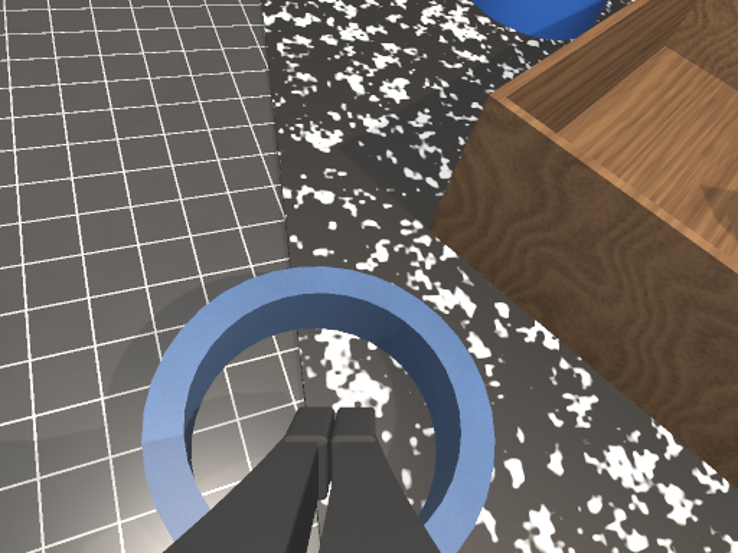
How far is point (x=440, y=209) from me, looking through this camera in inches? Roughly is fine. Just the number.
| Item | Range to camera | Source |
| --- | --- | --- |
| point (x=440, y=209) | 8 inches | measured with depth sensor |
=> 8
